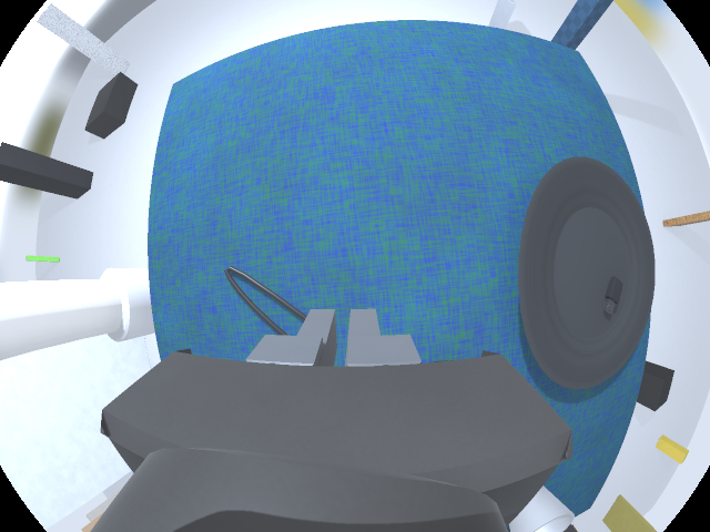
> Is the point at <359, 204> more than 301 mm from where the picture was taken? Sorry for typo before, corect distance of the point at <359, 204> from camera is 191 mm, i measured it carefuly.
No.
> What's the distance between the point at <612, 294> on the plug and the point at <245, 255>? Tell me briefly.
It comes to 345 mm.
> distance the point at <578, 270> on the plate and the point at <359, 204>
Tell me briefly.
It comes to 206 mm.
